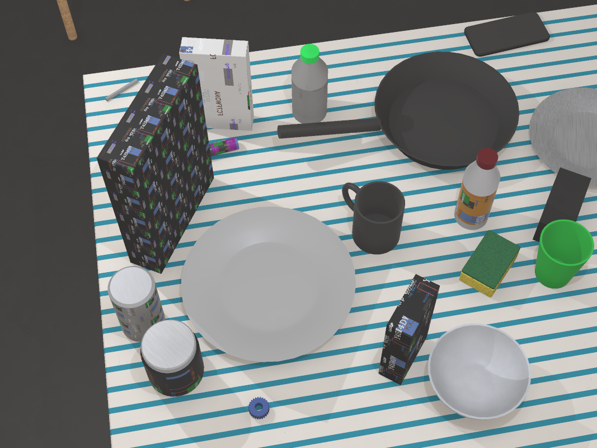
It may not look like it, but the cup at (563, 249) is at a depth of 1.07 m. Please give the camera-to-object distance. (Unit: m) 1.07 m from the camera.
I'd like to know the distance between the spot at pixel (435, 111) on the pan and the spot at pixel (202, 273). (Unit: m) It comes to 0.36 m.
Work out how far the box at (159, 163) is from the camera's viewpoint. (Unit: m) 0.96 m from the camera.
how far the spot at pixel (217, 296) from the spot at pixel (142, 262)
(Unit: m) I get 0.09 m.
